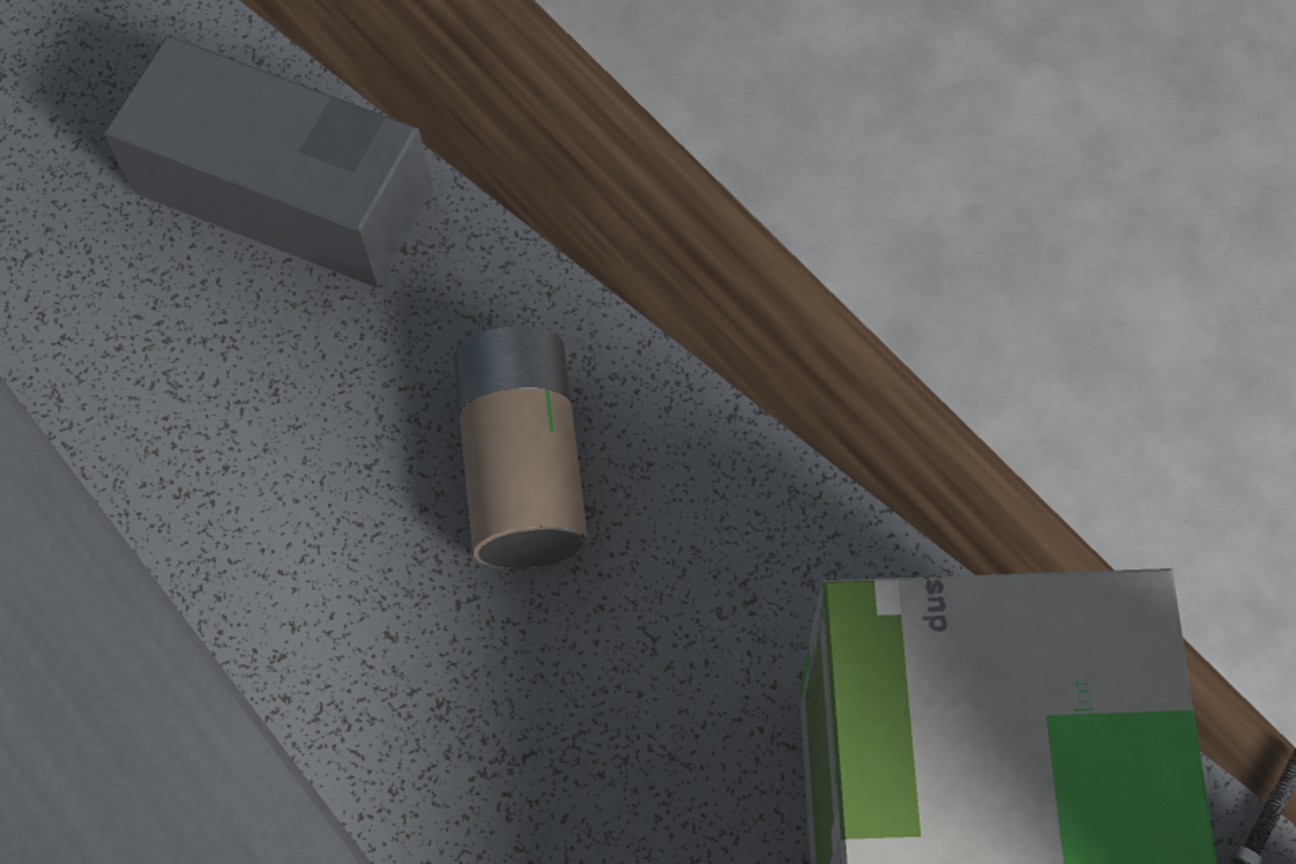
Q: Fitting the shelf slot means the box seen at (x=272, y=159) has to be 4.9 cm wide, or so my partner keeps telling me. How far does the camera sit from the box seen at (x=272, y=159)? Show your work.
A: Real size ≈ 4.1 cm
Opposite edges: (240, 234), (298, 83)
Size in pixels = √((298 − 240)² + (234 − 83)²) = 162 px
Focal length ≈ 1890 px
Depth = focal length × real size ÷ size in pixels = 1890 × 4.1 ÷ 162 = 47.8 cm
